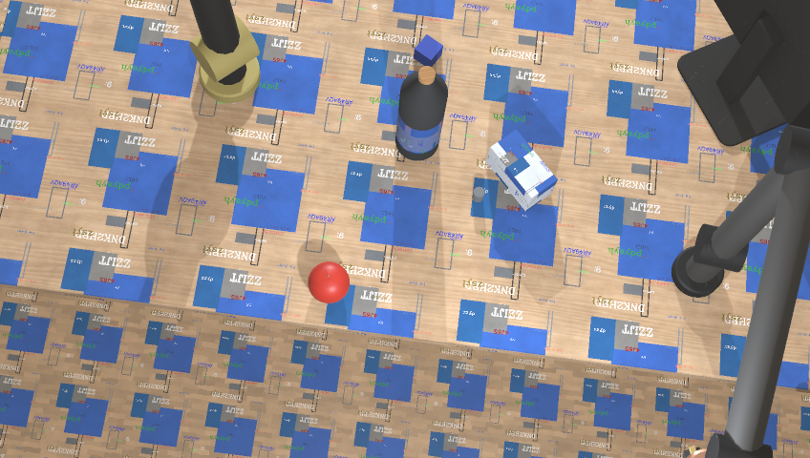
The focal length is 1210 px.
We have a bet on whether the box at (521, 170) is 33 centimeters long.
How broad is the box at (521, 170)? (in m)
0.09 m

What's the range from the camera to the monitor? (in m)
2.28 m

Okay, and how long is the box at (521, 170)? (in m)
0.14 m

